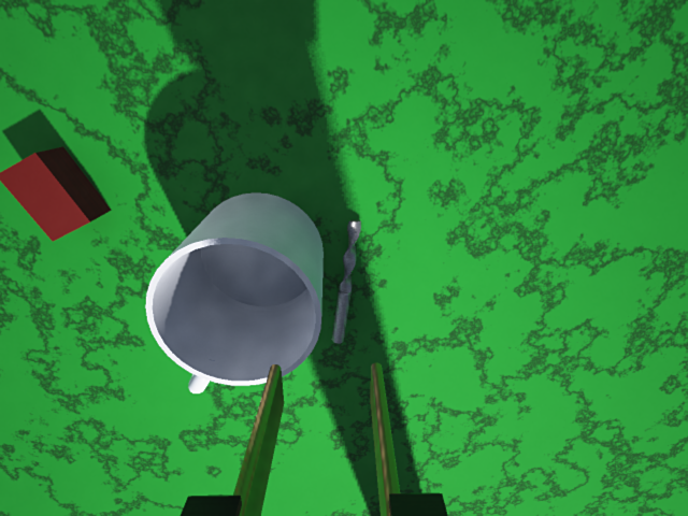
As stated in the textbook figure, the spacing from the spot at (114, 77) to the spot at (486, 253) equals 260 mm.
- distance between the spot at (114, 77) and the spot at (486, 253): 260 mm.
